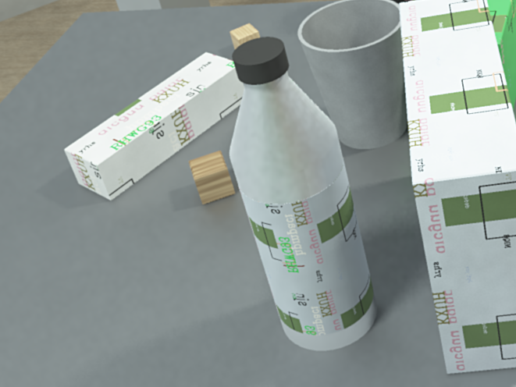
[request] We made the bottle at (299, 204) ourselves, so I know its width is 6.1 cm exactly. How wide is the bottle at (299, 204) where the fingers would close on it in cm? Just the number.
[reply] 6.1
